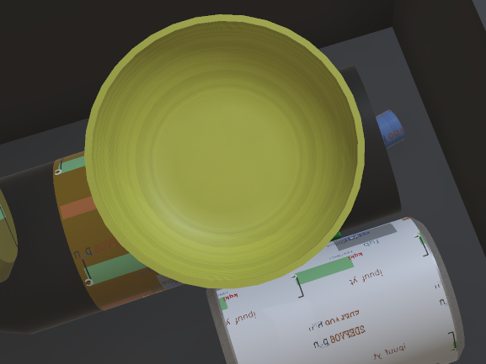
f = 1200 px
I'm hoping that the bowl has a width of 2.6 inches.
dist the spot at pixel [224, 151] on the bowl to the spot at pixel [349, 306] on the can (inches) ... 3.6
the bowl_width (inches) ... 4.7
